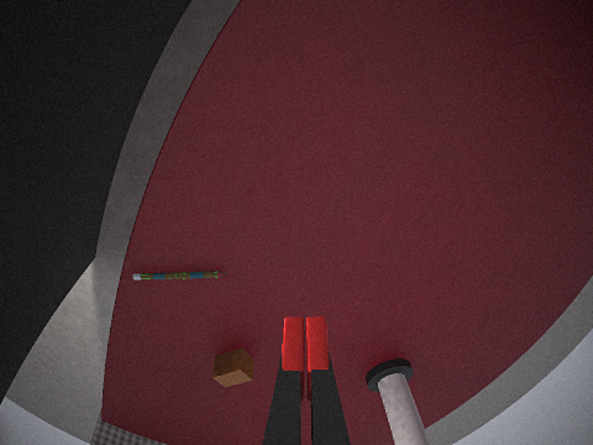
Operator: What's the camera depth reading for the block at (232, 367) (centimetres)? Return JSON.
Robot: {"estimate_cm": 36.7}
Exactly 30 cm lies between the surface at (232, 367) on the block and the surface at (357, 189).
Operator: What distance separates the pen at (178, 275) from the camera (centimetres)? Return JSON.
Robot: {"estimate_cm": 32}
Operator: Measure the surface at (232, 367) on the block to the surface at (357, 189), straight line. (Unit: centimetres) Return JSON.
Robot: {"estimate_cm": 30}
